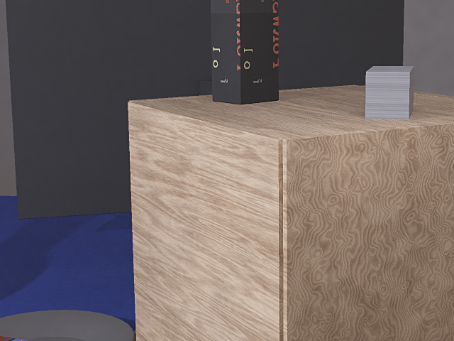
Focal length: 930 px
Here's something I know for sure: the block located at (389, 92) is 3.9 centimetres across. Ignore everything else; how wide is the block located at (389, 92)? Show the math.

Physical size ≈ 3.9 cm (given)
Answer: 3.9 cm
